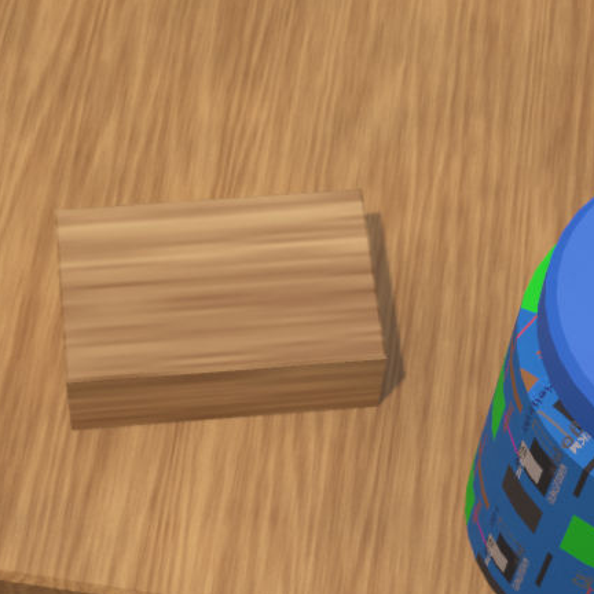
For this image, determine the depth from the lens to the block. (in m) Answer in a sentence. The depth of the block is 0.49 metres.
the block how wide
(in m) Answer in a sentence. Width-wise, the block comes in at 0.055 metres.
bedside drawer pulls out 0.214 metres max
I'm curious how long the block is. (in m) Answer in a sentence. The true length of the block, not its pixel size, is 0.078 metres.
